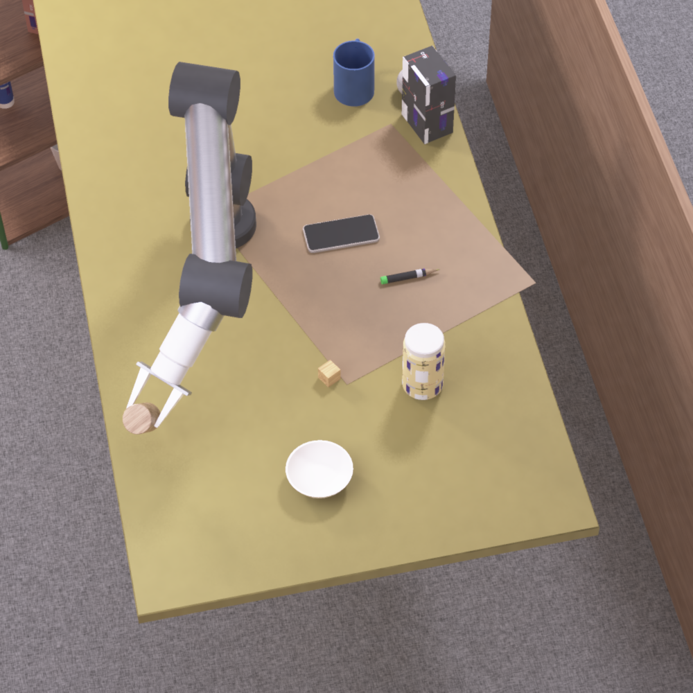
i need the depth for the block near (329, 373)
3.53 meters
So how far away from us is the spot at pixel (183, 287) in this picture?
3.3 meters
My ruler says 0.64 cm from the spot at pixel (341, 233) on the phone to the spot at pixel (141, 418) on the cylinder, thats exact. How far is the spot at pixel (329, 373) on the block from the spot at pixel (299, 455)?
0.18 meters
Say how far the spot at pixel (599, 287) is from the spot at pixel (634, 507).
0.5 meters
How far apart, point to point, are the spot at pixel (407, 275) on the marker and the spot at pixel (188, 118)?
0.56 meters
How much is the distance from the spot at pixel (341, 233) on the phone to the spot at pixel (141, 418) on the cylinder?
About 0.64 meters, going by the photo. Is 0.64 cm a typo?
